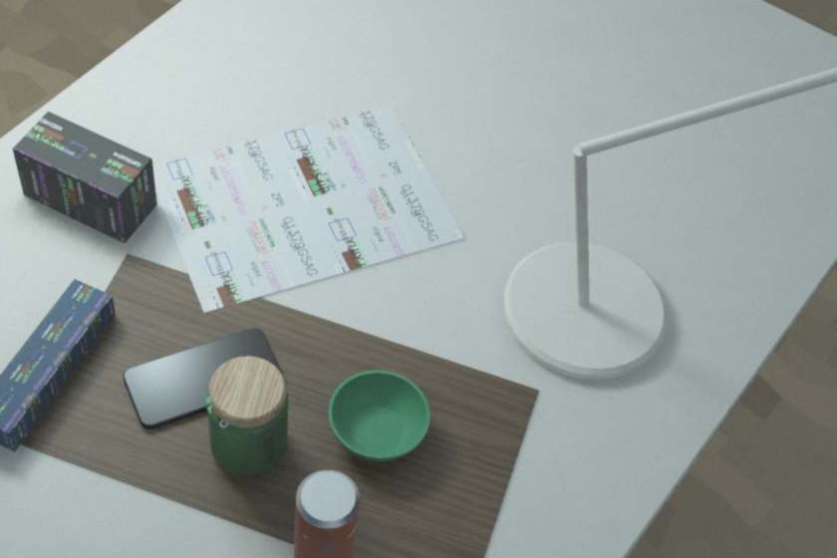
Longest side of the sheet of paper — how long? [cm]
29.5 cm or so.
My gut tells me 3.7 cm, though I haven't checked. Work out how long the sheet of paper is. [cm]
close to 29.5 cm
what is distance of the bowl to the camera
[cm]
That's 125.1 cm.
